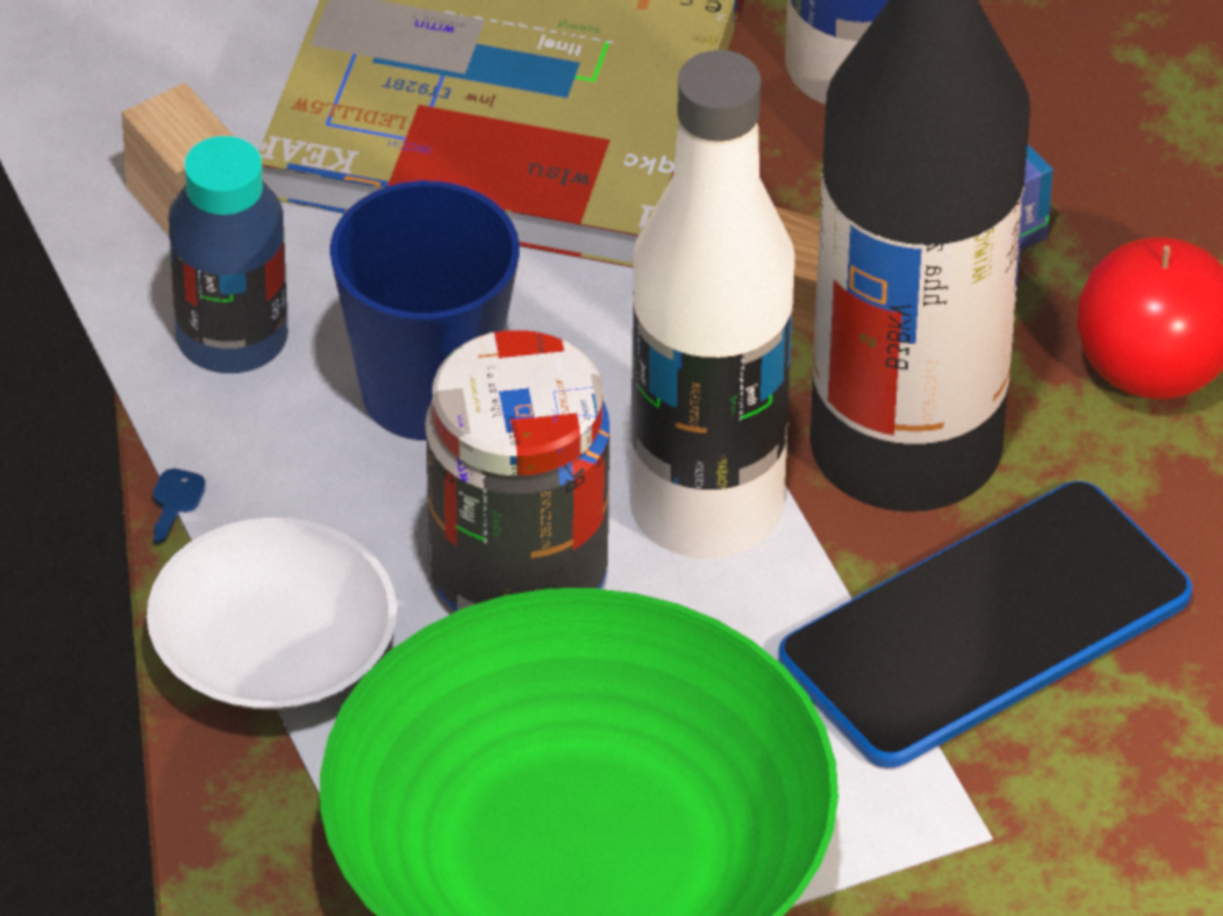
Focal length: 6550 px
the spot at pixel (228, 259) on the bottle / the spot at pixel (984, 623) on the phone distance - 0.33 meters
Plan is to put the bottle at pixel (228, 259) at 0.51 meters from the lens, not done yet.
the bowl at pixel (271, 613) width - 0.09 meters
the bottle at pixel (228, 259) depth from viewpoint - 2.55 meters
